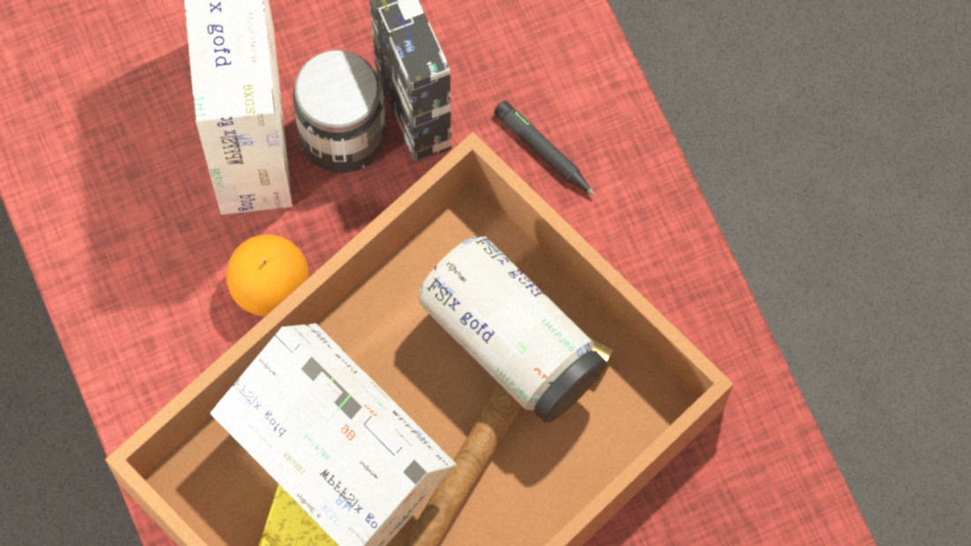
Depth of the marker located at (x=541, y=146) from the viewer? 6.9 feet
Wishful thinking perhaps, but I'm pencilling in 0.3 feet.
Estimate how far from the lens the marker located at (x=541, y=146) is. 6.9 feet
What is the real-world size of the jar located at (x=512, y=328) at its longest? 0.5 feet
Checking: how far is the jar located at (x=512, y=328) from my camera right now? 6.5 feet
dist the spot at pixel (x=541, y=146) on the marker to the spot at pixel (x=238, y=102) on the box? 1 foot
